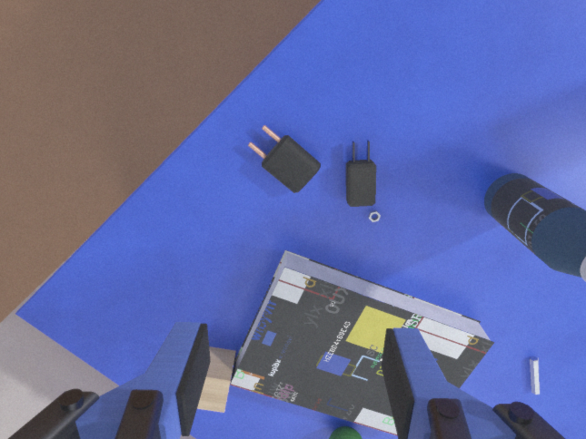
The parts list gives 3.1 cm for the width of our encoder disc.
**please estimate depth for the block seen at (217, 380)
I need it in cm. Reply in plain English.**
Its depth is about 41.7 cm.

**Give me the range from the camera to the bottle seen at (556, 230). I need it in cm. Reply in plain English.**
Depth: 29 cm.

